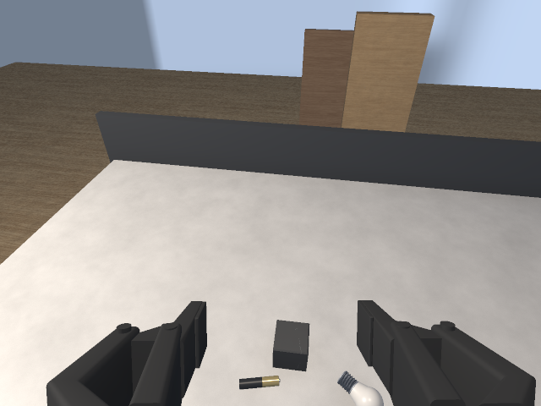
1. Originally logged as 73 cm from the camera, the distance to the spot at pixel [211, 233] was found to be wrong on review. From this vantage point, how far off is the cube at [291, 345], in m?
~0.374 metres
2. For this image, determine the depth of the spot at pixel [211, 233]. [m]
~0.579 metres
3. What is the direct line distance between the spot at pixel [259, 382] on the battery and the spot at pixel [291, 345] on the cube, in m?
~0.053 metres
